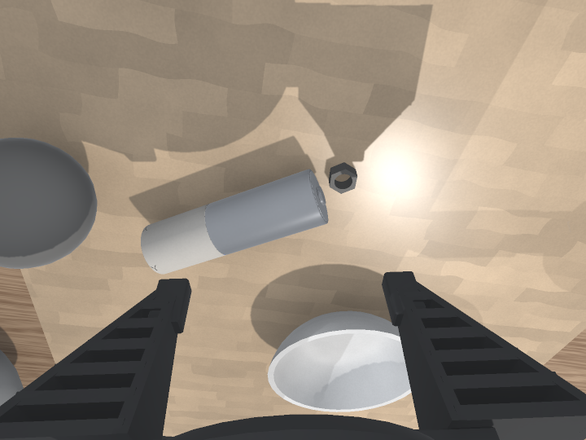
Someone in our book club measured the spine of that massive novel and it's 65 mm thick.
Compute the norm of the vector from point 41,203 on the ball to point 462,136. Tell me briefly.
Just about 138 mm.
